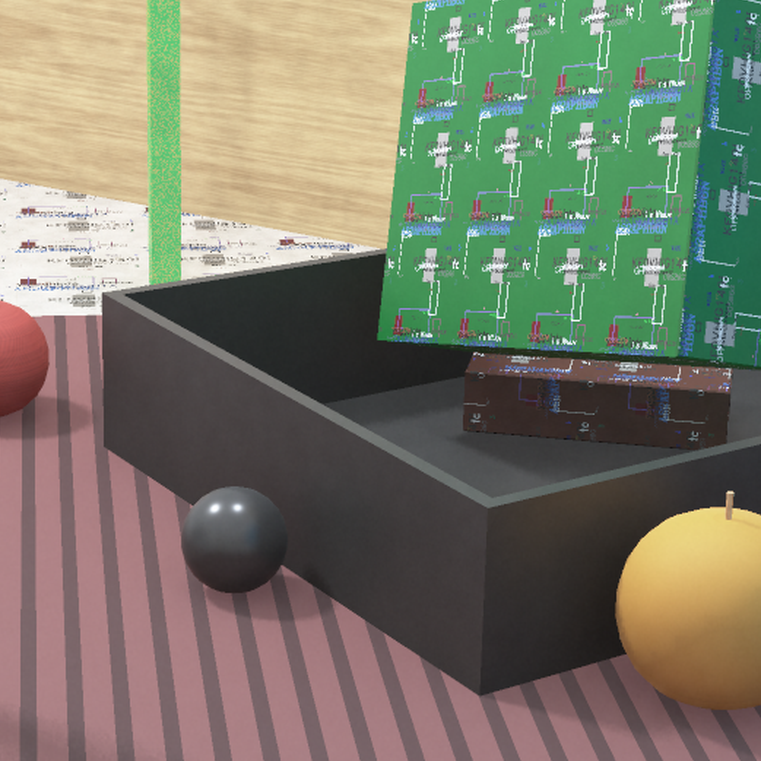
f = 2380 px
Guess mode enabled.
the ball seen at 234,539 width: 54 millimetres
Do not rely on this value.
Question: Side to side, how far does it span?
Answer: Approximately 41 millimetres.

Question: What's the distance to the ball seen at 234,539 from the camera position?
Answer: Approximately 931 millimetres.

